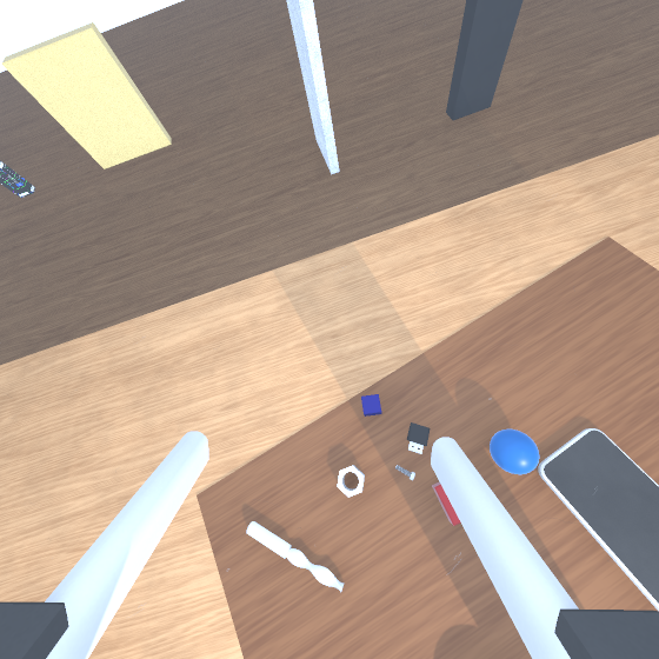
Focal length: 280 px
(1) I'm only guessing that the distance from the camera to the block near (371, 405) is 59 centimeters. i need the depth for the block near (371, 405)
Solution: 31 centimeters.
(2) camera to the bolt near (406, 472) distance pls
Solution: 29.2 centimeters.
